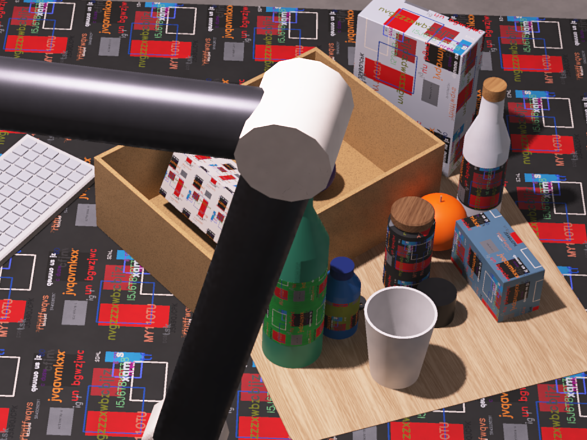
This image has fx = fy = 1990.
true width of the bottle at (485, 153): 0.2 feet
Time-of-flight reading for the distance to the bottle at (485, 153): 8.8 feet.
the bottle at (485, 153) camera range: 8.8 feet
